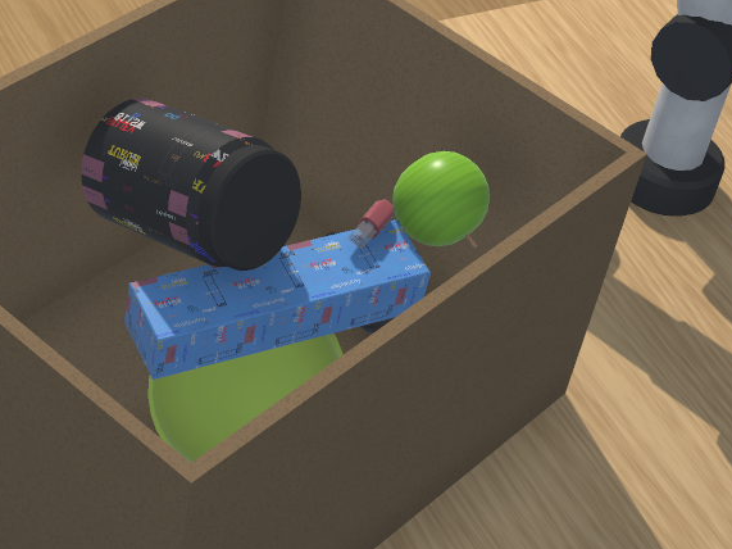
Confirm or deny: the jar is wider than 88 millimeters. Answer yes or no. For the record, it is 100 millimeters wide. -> yes
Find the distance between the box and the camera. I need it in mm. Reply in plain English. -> It's 1468 millimeters away.
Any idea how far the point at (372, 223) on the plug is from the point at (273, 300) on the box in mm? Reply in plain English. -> It comes to 108 millimeters.
